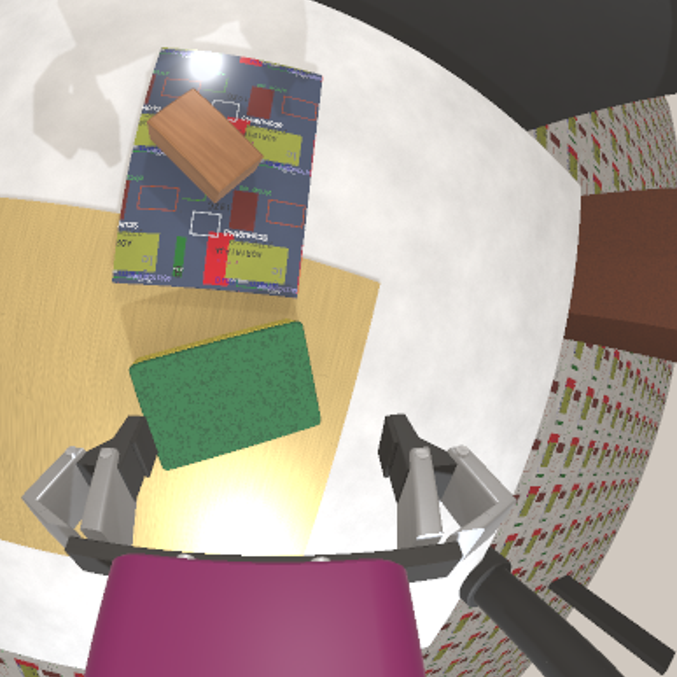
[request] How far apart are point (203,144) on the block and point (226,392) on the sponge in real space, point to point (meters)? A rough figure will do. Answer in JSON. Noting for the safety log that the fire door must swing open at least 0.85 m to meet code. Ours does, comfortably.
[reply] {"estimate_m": 0.15}
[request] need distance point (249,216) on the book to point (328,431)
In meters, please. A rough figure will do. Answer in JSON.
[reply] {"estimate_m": 0.17}
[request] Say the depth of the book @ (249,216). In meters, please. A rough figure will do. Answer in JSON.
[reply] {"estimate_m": 0.23}
